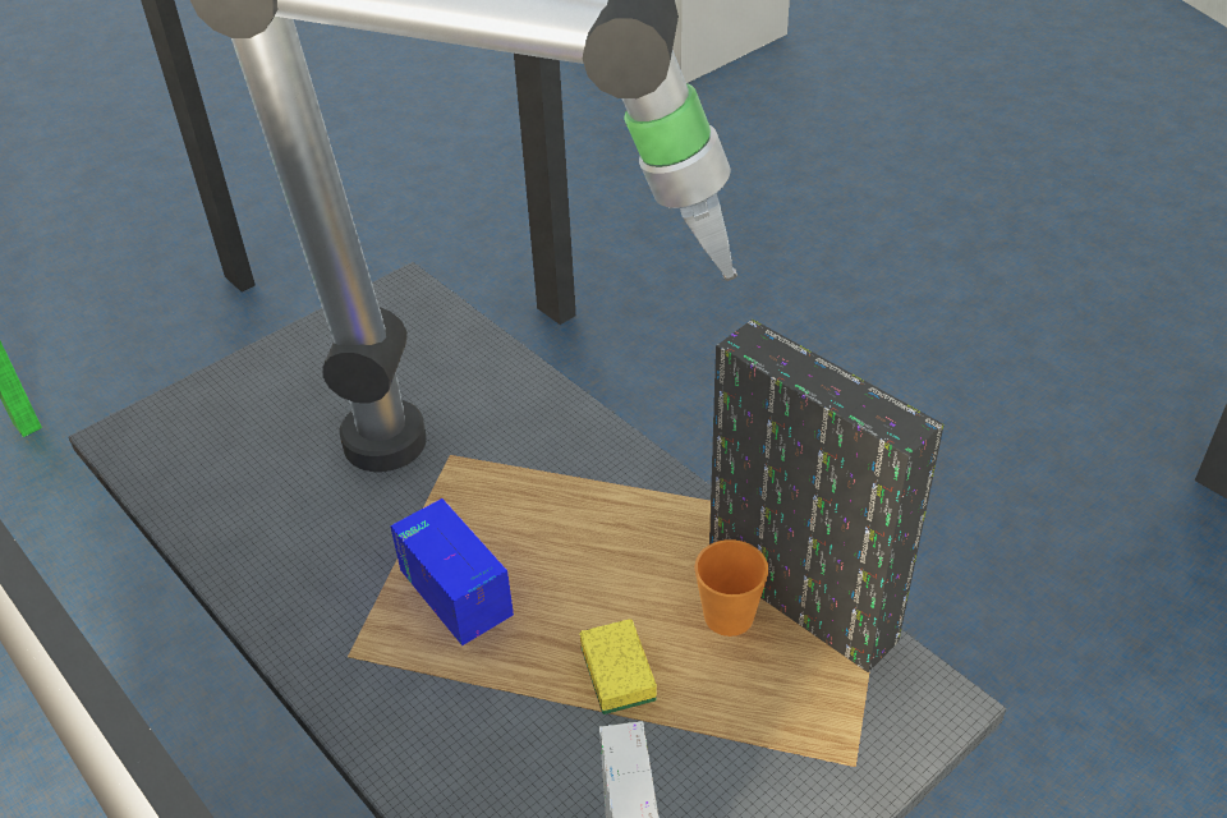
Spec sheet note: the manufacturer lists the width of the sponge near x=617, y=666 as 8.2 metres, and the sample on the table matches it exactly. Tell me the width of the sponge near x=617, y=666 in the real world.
About 0.06 metres, going by the photo. Is 8.2 metres a typo?
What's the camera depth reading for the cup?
1.33 metres
